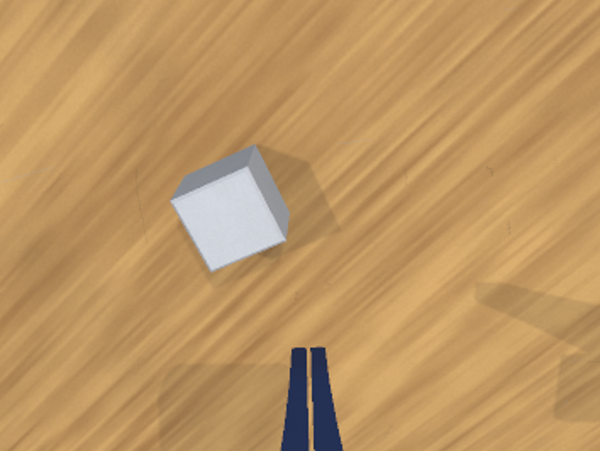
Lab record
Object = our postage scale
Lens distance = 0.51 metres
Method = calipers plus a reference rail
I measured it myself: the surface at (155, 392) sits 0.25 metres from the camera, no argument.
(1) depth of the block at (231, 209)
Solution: approx. 0.195 metres
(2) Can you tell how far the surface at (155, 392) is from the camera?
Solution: 0.25 metres
